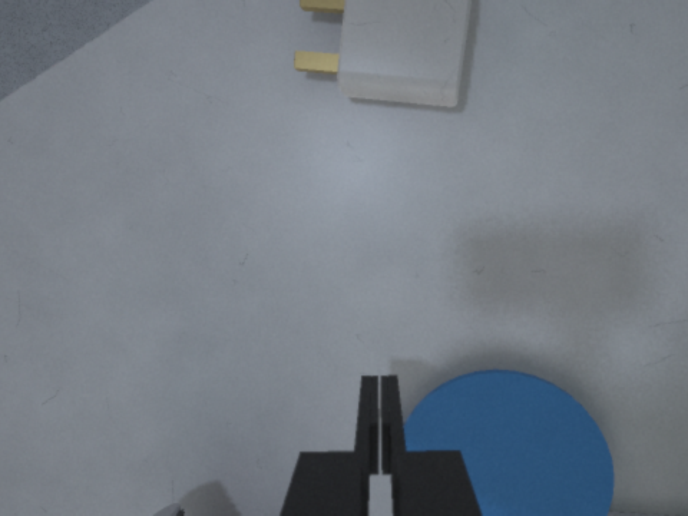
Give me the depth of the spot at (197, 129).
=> The depth of the spot at (197, 129) is 19.3 centimeters.
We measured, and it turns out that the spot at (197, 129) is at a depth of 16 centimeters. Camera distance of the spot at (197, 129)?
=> The camera is separated from the spot at (197, 129) by 16 centimeters.
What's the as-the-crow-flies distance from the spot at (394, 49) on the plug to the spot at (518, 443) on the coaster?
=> Between the spot at (394, 49) on the plug and the spot at (518, 443) on the coaster, the distance is 13 centimeters.
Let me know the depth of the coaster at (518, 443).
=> In camera coordinates, the coaster at (518, 443) has a depth of 14.4 centimeters.
